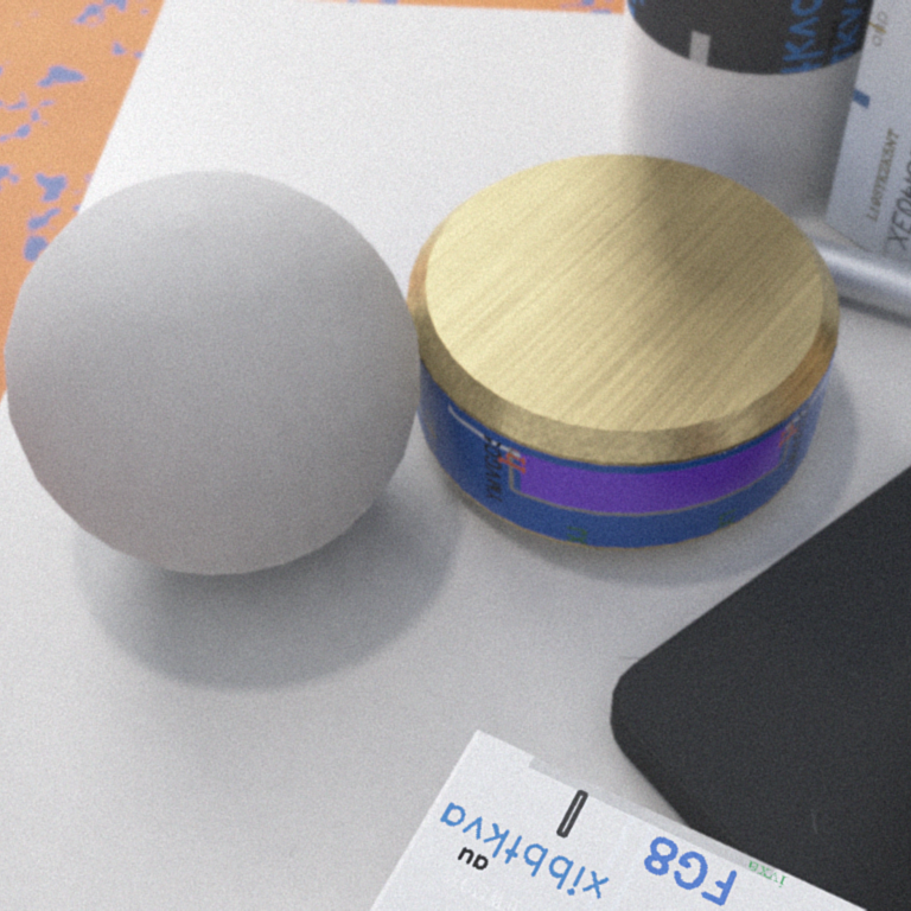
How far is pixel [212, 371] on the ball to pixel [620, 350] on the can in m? Around 0.077 m.
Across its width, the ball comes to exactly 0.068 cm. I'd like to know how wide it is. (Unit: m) About 0.068 m, going by the photo. Is 0.068 cm a typo?
